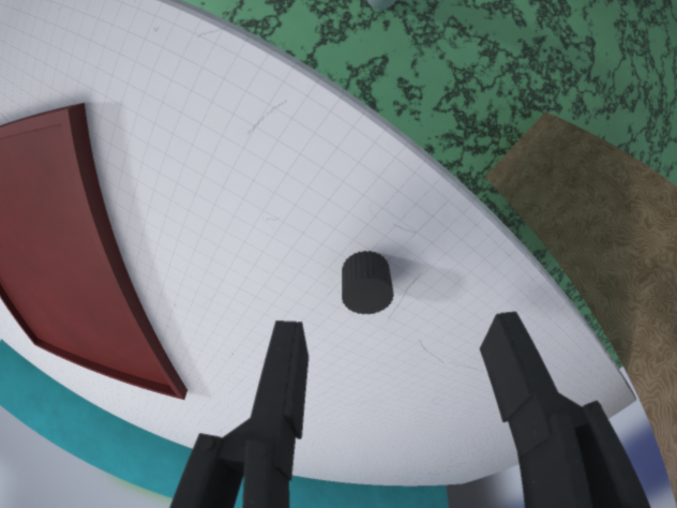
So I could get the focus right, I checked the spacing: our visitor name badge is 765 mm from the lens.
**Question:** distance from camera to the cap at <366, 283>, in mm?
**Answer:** 148 mm

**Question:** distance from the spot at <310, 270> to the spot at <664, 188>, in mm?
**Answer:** 831 mm

